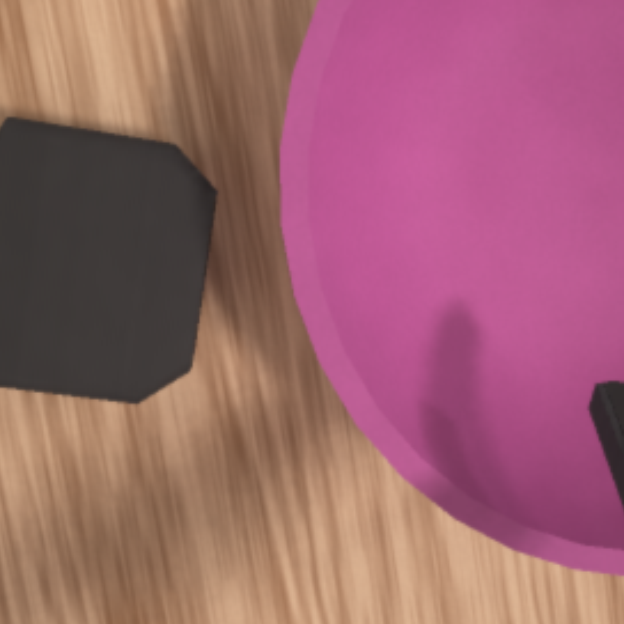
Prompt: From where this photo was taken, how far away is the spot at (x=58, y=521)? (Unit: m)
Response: 0.112

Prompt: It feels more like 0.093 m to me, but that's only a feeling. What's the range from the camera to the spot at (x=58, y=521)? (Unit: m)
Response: 0.112

